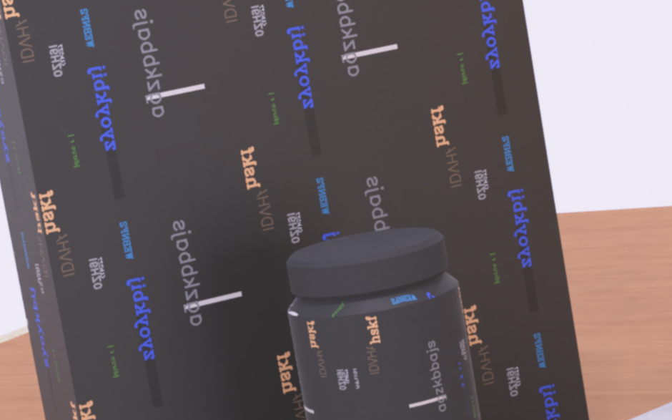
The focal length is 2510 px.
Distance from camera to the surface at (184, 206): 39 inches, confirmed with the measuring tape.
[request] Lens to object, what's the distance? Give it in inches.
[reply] Relative to the camera, the surface at (184, 206) sits at a depth of 39 inches.
